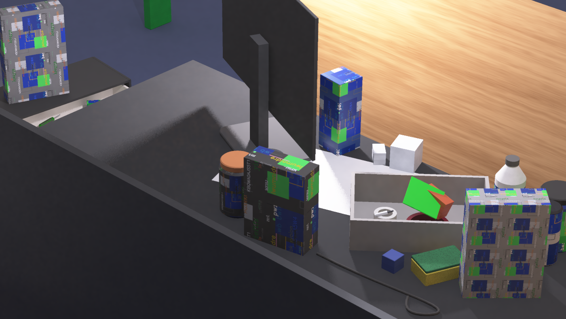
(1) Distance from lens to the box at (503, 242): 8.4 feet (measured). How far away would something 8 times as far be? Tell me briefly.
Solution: That would be 67.2 feet.
